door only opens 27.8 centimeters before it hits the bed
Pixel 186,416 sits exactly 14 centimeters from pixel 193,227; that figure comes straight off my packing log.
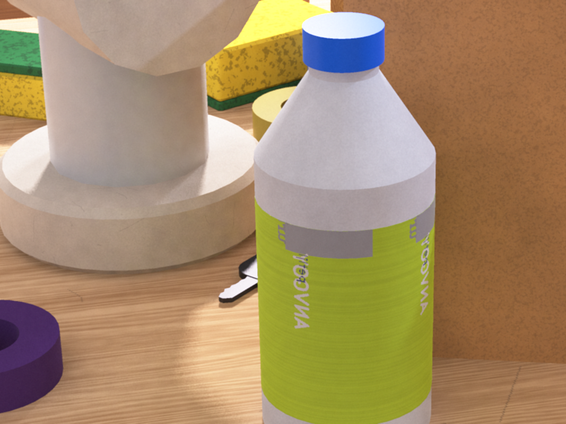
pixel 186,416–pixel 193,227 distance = 14 centimeters
